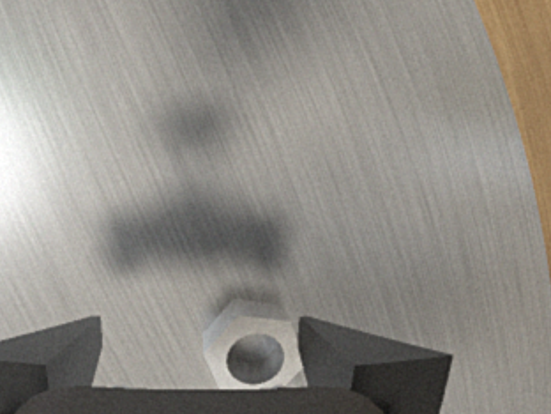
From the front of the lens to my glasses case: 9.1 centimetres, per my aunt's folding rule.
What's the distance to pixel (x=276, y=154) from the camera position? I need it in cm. About 20 centimetres.
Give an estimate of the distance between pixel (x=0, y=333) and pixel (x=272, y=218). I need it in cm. About 14 centimetres.
